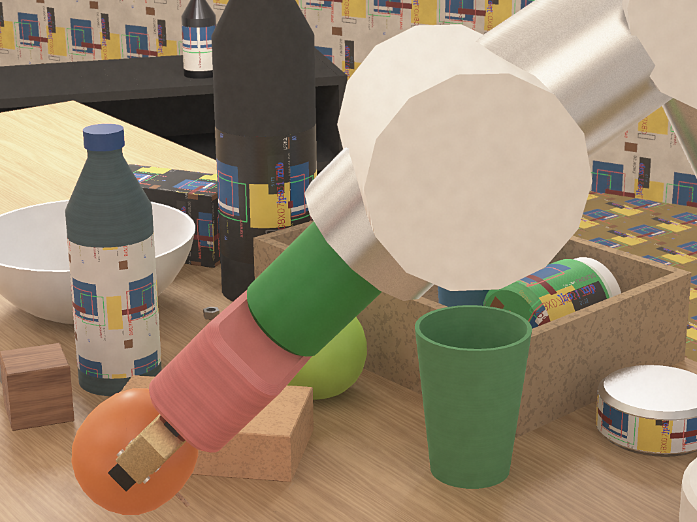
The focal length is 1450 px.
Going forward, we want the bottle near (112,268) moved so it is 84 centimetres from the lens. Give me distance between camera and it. 106.8 centimetres
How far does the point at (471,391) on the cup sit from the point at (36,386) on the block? 32.5 centimetres
